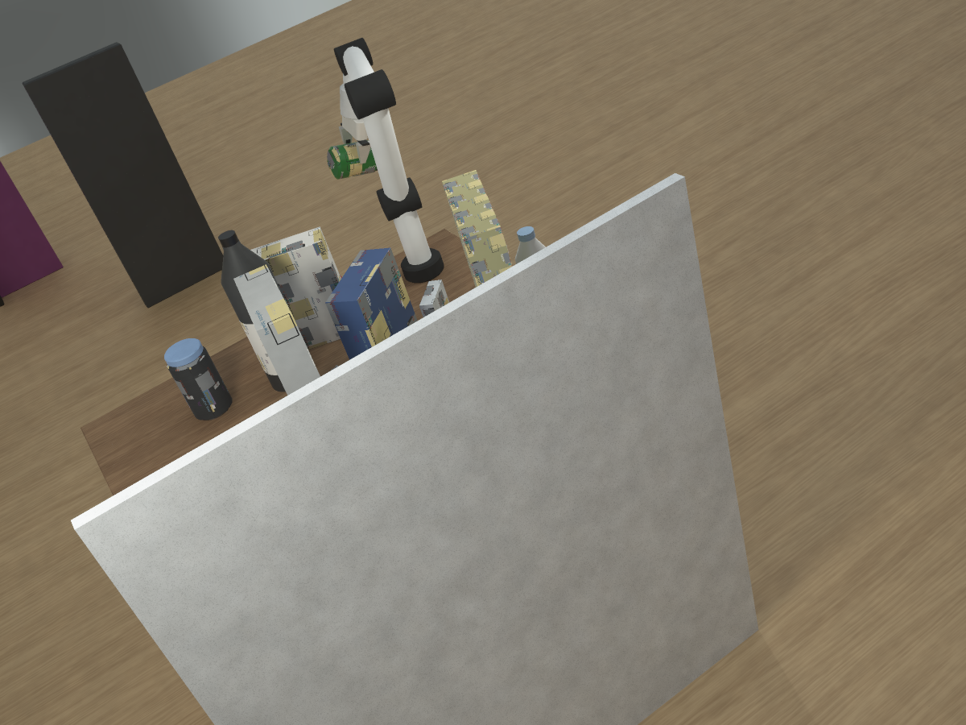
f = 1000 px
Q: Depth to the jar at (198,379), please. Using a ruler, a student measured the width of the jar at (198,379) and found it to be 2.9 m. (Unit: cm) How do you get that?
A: 2.9 m can't be right, so I'll go by the picture.
Physical size ~ 7.1 cm
Edge pixels: (179, 389), (216, 370)
Size in the image = sqrt((216 - 179)**2 + (389 - 370)**2) = 42 px
Depth = focal length * physical size / size in the image = 1000 * 7.1 / 42 = 169.0 cm
